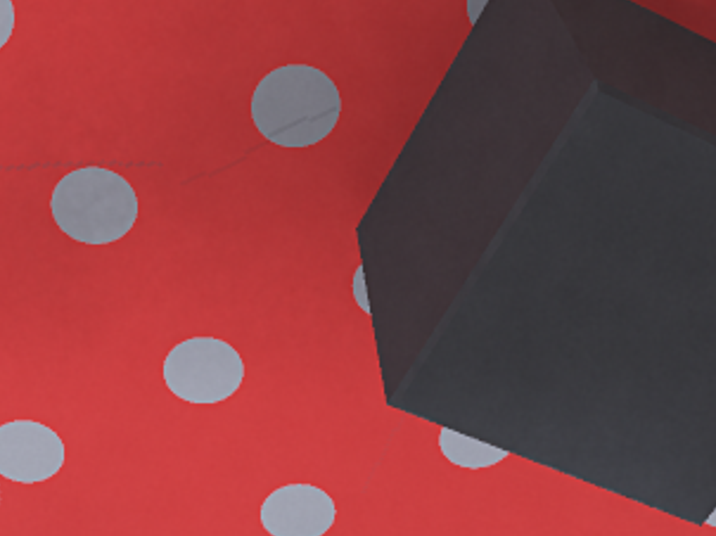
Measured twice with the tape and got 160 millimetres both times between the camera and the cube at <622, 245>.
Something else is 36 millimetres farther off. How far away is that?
196 millimetres.
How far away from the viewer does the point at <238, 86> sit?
195 millimetres.
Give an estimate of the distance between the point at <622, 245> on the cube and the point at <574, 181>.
10 millimetres.
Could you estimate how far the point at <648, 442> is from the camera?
174 millimetres.
